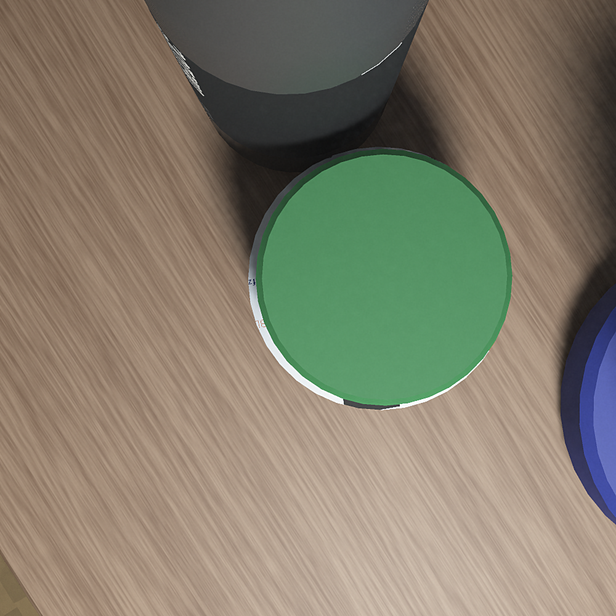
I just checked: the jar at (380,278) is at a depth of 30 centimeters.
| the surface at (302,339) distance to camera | 30 centimeters |
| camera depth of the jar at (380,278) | 30 centimeters |
